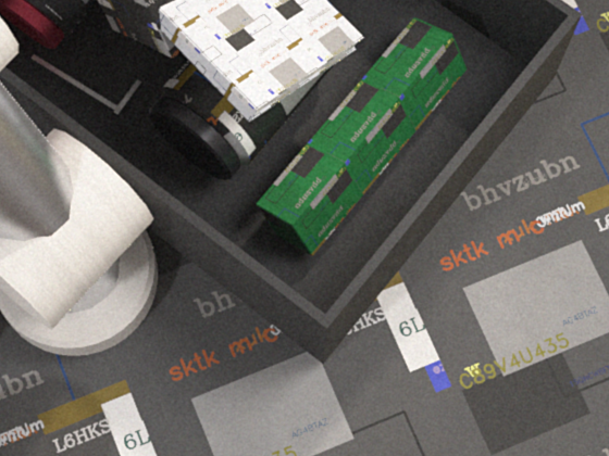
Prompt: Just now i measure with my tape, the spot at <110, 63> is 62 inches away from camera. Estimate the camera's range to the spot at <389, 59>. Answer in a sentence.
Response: The z-distance from the camera to the spot at <389, 59> is 59.8 inches.

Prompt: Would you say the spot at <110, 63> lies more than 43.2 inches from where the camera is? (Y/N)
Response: Y.

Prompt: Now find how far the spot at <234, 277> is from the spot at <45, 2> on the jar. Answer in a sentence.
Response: Between the spot at <45, 2> on the jar and the spot at <234, 277>, the distance is 13.3 inches.

